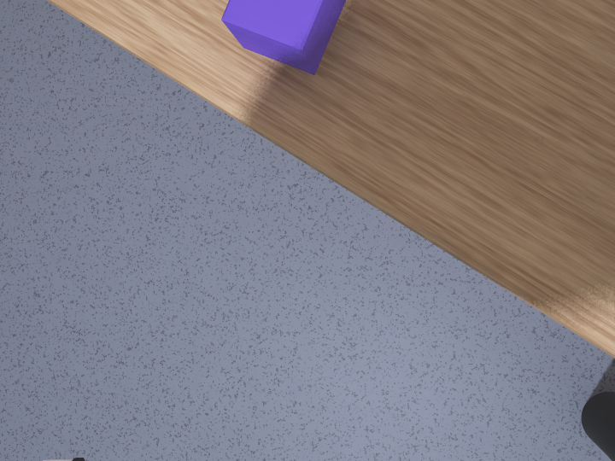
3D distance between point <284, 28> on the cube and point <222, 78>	4.1 cm
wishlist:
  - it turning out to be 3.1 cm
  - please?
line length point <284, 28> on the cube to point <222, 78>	4.1 cm
